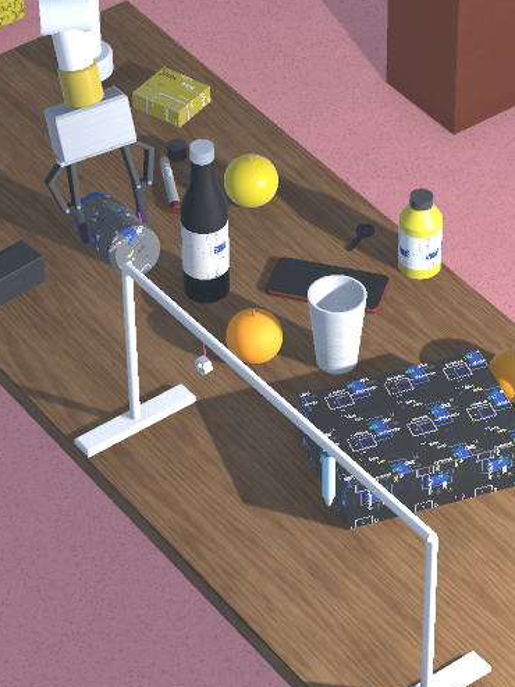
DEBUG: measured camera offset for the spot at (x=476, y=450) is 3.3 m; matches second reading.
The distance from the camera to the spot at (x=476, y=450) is 3.3 m.
